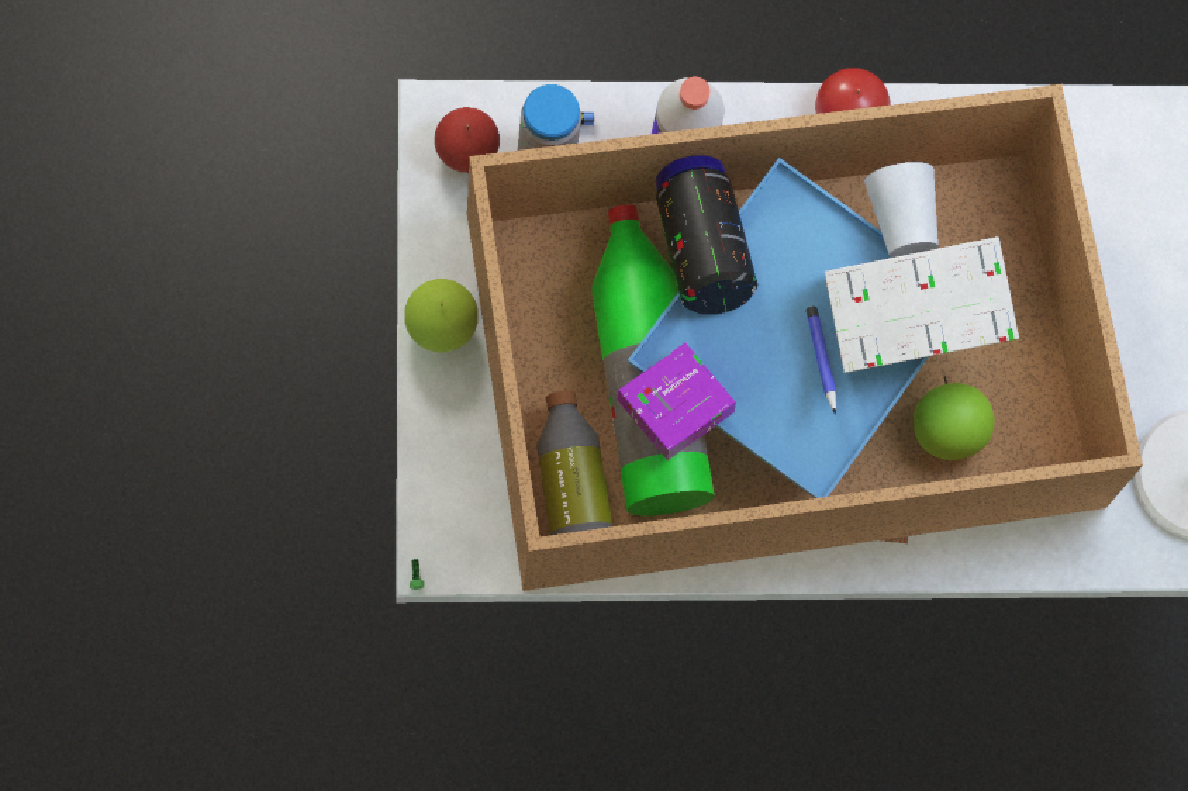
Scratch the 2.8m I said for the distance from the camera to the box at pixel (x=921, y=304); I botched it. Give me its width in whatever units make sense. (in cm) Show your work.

Distance from the camera ~ 305.4 cm
Edge pixels: (911, 255), (931, 355)
Span in pixels = sqrt((931 - 911)**2 + (355 - 255)**2) = 102 px
Focal length ~ 3140 px
Real span = distance from the camera * span in pixels / focal length = 305.4 * 102 / 3140 = 9.9 cm
